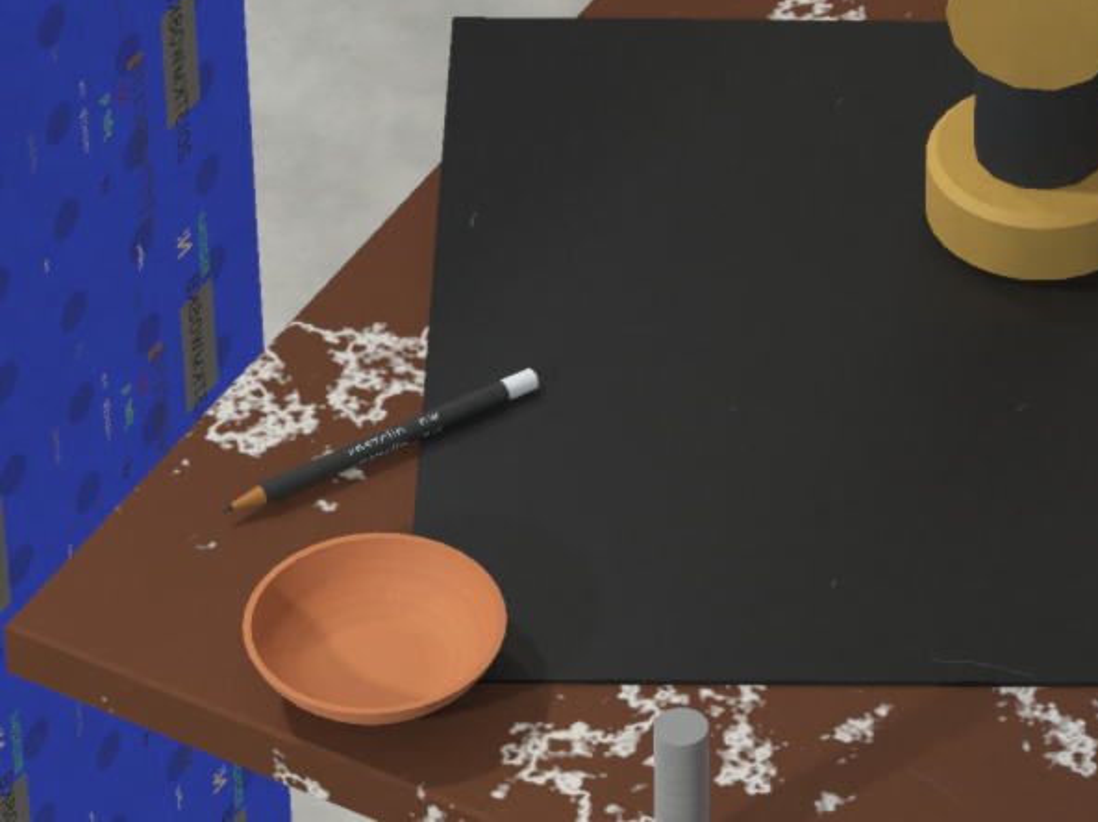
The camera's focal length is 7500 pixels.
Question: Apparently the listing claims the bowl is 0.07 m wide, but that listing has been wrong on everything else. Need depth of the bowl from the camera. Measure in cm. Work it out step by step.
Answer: Physical size ~ 9.8 cm
Opposite edges: (243, 628), (504, 628)
Size in pixels = 504 - 243 = 261 px
Depth = focal length * physical size / size in pixels = 7500 * 9.8 / 261 = 281.6 cm
